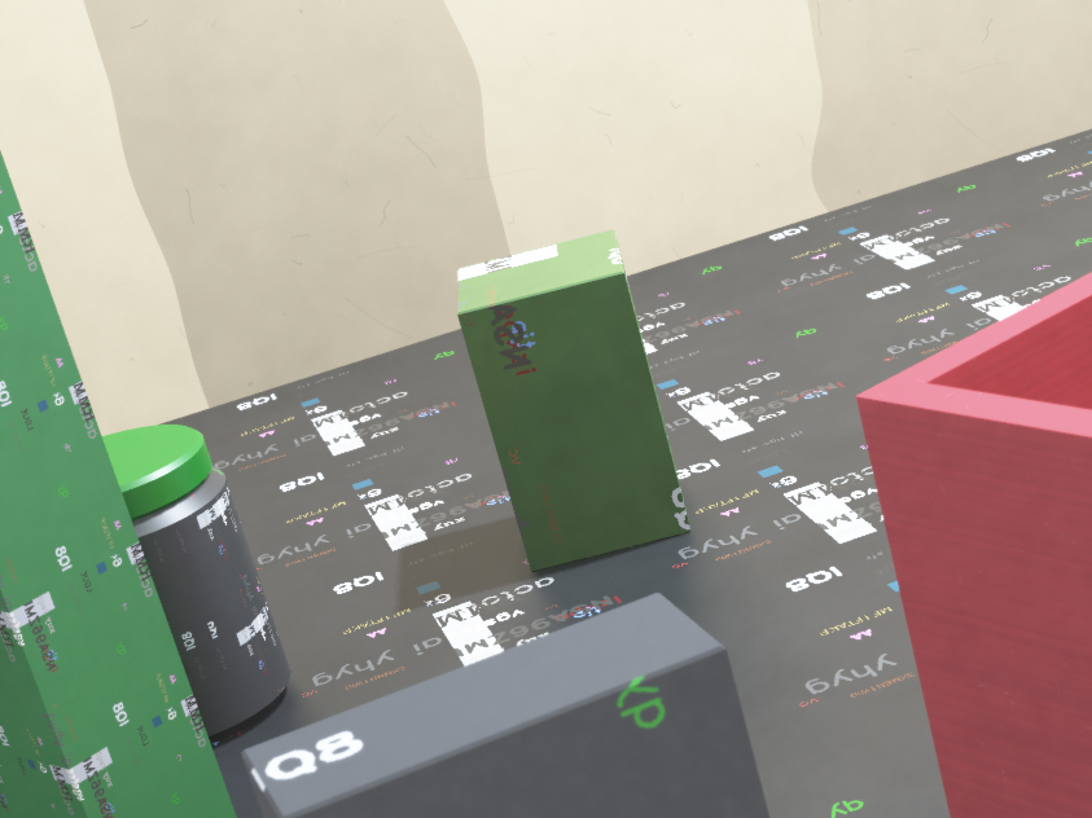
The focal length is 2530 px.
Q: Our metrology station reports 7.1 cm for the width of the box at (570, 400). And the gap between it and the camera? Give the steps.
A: Physical size = 7.1 cm (as stated)
Edges: (489, 422), (652, 380)
Size in the image = √((652 − 489)² + (422 − 380)²) = 168 px
Depth = focal length × physical size ÷ size in the image = 2530 × 7.1 ÷ 168 = 106.9 cm
